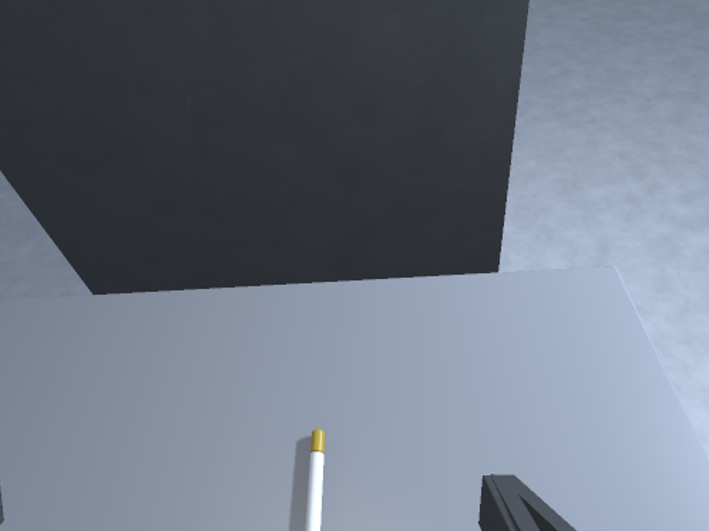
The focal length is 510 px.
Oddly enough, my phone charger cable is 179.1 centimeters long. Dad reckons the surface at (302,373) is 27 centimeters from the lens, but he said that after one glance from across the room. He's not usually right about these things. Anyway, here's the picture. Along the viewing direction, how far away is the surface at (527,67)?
The depth at the surface at (527,67) is 196.5 centimeters.
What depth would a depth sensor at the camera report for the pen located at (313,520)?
The depth of the pen located at (313,520) is 27.1 centimeters.
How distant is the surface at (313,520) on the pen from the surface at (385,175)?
Measured in 3D, the distance from the surface at (313,520) on the pen to the surface at (385,175) is 52.3 centimeters.
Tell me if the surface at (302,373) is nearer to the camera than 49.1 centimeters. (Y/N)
Y.
